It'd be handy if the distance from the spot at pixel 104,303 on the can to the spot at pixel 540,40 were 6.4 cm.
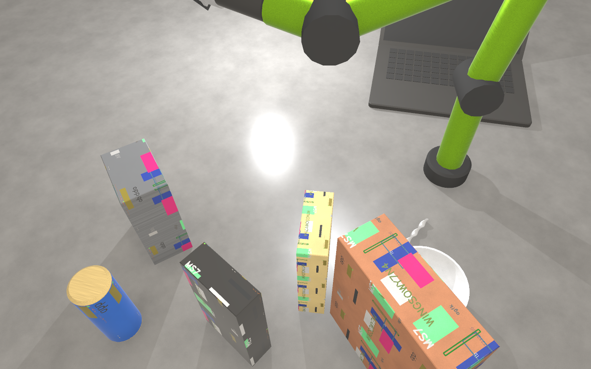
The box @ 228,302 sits 46.8 cm from the camera.
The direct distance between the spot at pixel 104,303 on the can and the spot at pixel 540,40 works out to 107.6 cm.
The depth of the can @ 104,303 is 53.3 cm.
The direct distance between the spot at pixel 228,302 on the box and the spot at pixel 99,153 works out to 52.1 cm.
